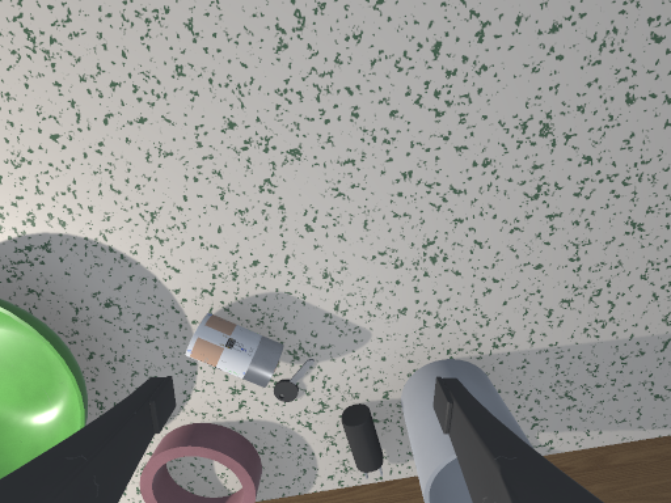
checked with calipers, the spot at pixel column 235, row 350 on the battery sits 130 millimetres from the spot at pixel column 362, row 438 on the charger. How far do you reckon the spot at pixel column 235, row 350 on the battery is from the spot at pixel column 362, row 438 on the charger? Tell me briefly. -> 130 millimetres, going by the figure you gave.
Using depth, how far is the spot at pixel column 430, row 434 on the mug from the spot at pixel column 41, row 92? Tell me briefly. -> It comes to 355 millimetres.
